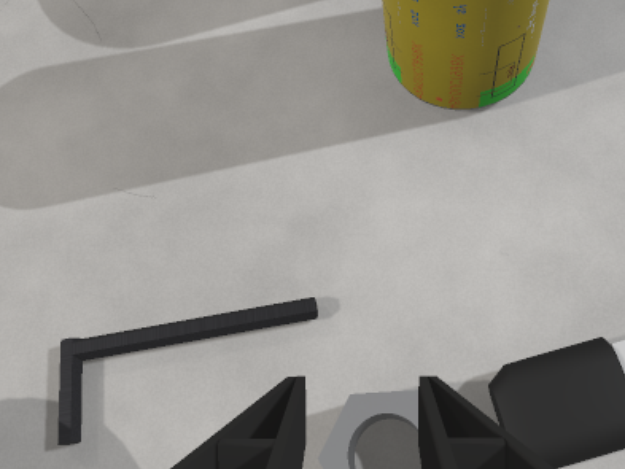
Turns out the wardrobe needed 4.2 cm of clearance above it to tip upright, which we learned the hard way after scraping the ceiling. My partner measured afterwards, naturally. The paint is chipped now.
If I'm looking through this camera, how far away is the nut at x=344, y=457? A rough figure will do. 18 cm
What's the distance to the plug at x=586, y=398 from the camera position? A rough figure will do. 18 cm
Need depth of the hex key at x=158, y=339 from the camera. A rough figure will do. 21 cm
